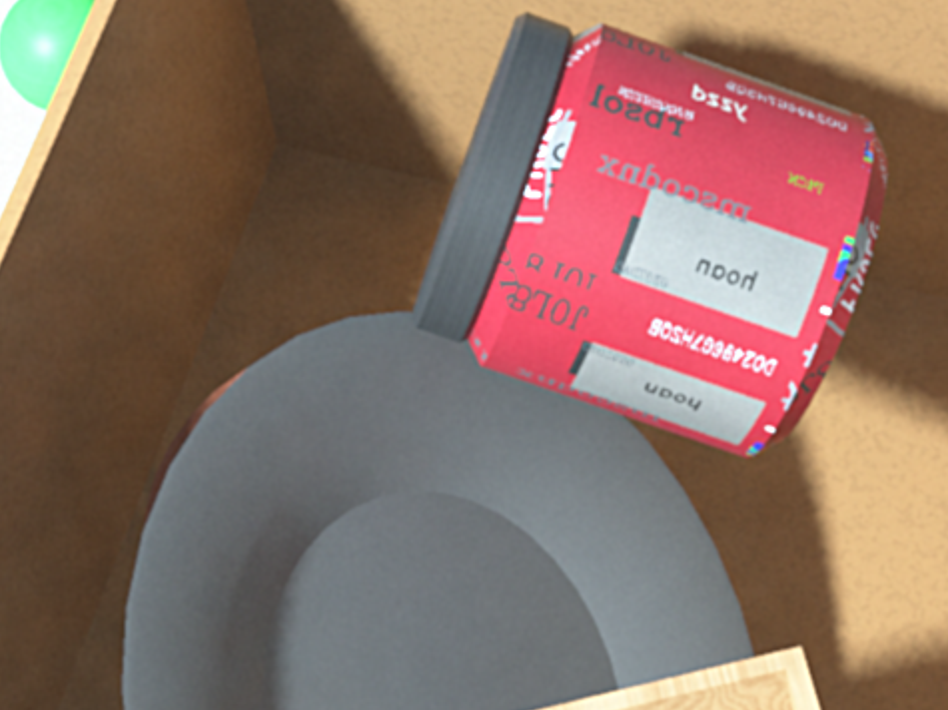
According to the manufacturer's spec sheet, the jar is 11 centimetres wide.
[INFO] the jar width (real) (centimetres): 11
